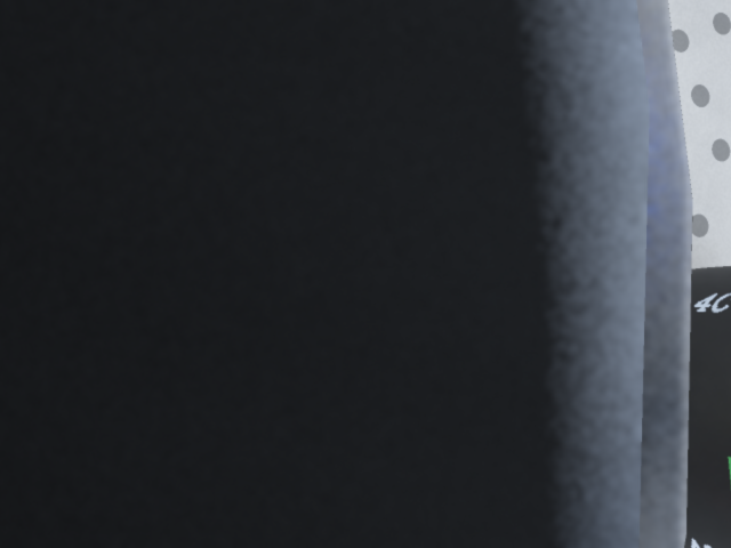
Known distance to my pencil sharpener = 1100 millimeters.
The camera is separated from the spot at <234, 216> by 4 millimeters.
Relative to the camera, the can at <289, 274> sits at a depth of 4 millimeters.
